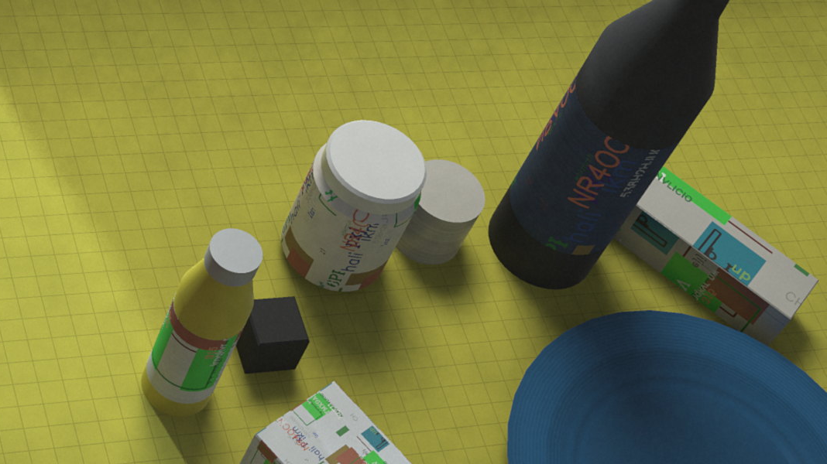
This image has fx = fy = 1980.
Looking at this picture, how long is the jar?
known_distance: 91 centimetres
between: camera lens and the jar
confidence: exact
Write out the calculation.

Depth ≈ 91.0 cm (as stated)
Opposite edges: (315, 284), (393, 128)
Size in the image = √((393 - 315)² + (284 - 128)²) = 174 px
Real size = depth × size in the image / focal length = 91.0 × 174 / 1980 = 8.0 cm
